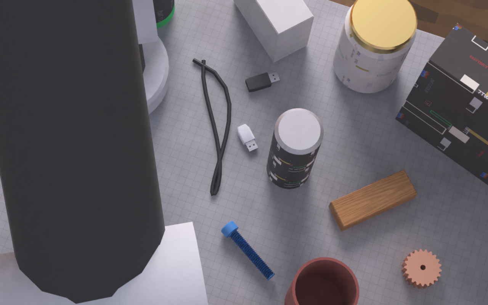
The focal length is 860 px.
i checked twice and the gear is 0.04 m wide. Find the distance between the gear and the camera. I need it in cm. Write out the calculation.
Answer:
Actual span ≈ 4.0 cm (your figure)
Edges: (407, 255), (434, 282)
Apparent span = √((434 - 407)² + (282 - 255)²) = 38 px
Distance = focal length × actual span / apparent span = 860 × 4.0 / 38 = 90.5 cm
